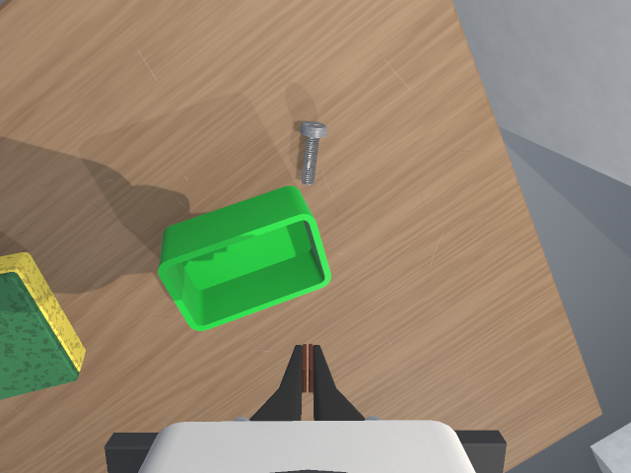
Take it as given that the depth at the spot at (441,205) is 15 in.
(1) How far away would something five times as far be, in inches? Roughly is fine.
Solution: That would be 75 in.
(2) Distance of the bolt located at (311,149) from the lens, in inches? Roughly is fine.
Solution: Depth: 12 in.
